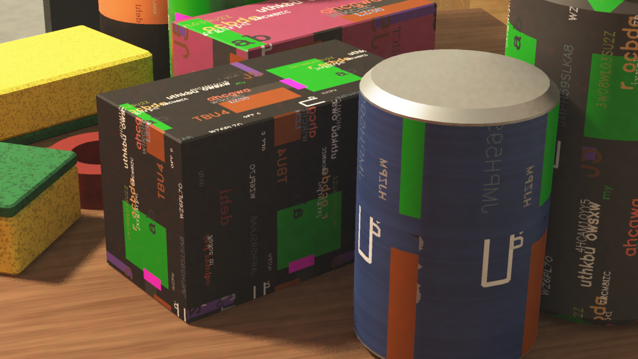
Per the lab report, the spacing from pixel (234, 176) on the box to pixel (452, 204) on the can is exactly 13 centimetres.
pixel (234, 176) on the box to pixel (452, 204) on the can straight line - 13 centimetres
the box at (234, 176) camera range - 63.9 centimetres
